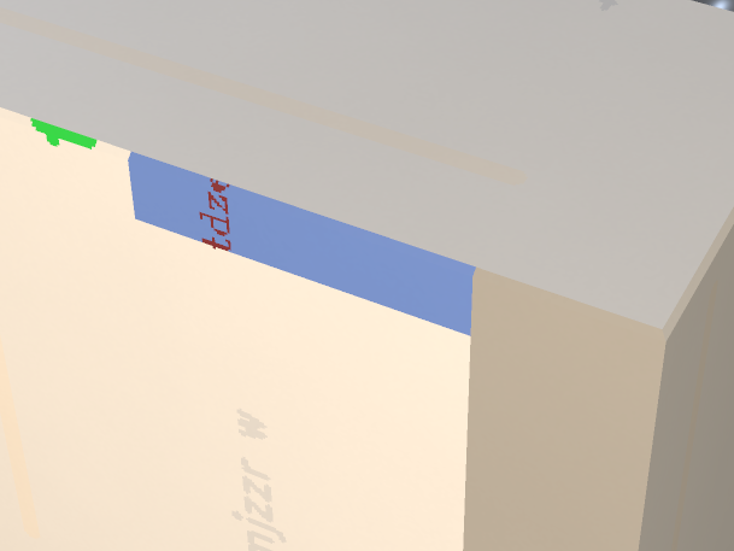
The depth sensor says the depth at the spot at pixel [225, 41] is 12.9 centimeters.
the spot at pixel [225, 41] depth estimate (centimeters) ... 12.9
